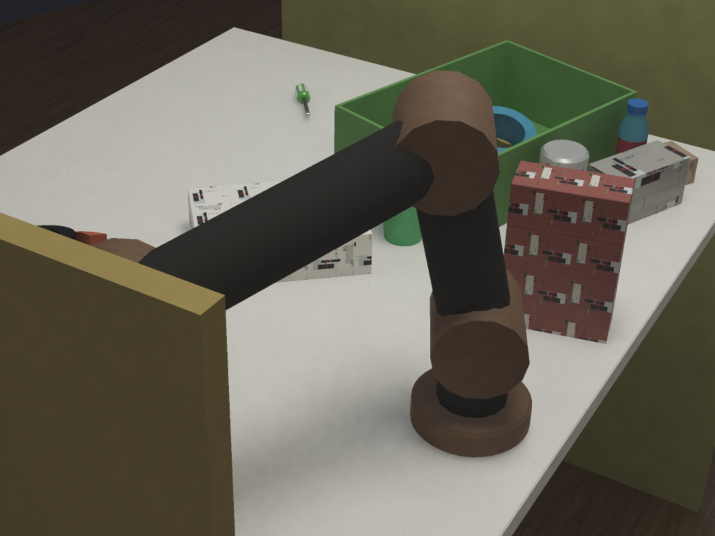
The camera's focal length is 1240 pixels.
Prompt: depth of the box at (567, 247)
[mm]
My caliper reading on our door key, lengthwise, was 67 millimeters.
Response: approximately 1469 millimeters

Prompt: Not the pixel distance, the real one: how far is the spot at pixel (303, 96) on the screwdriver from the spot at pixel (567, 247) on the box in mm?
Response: approximately 732 millimeters

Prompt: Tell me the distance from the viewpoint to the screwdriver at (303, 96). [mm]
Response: approximately 2063 millimeters

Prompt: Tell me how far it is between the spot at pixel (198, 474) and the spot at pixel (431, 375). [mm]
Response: approximately 776 millimeters

